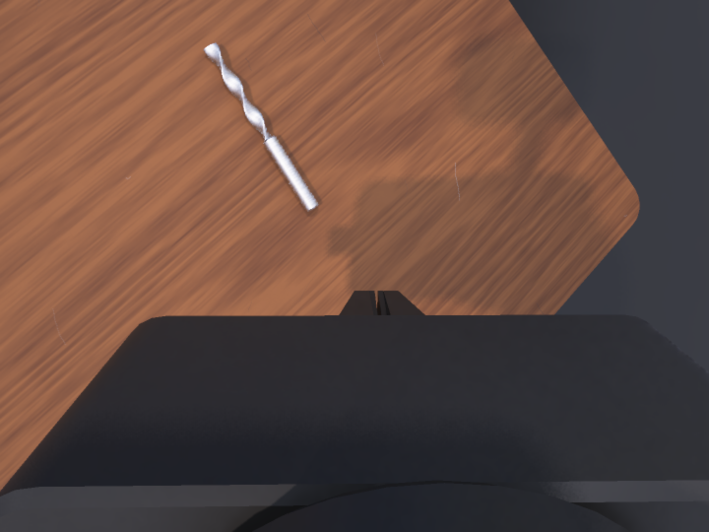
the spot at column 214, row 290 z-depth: 23.1cm
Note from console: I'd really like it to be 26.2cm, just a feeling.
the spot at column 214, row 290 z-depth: 23.1cm
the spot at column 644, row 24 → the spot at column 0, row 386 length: 43.4cm
